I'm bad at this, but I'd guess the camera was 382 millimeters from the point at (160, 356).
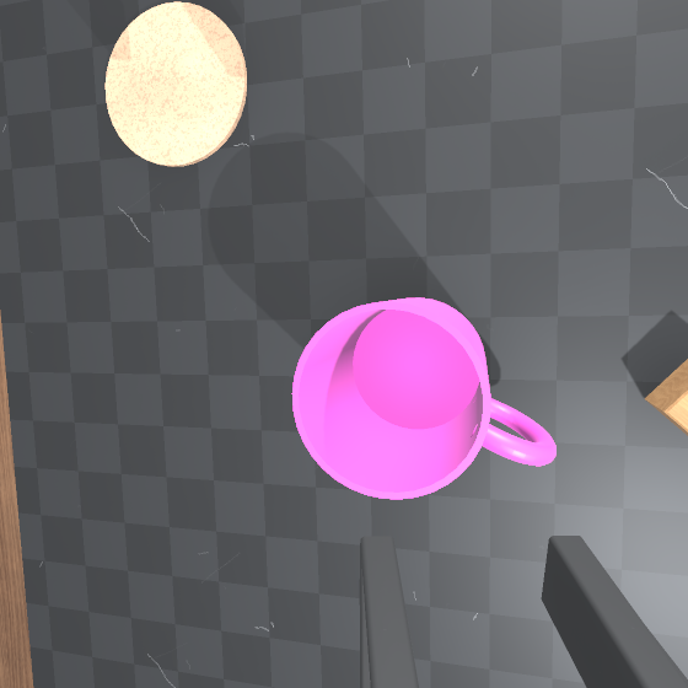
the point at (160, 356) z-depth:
361 millimeters.
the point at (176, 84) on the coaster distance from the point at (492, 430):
284 millimeters.
